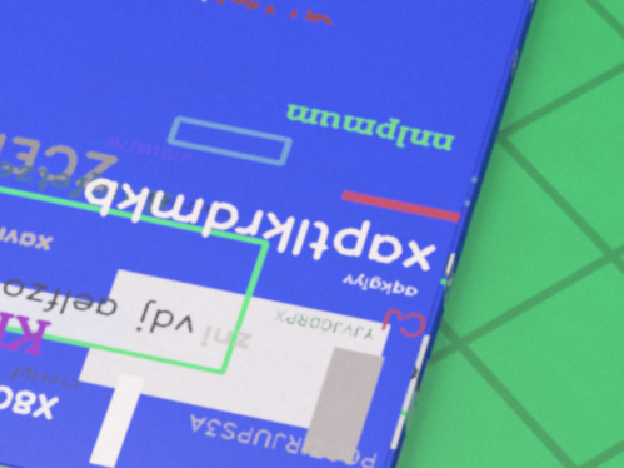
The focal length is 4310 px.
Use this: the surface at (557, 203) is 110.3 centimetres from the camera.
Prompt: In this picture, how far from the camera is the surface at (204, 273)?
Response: Depth: 107.5 centimetres.

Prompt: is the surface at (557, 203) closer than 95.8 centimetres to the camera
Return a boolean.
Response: False

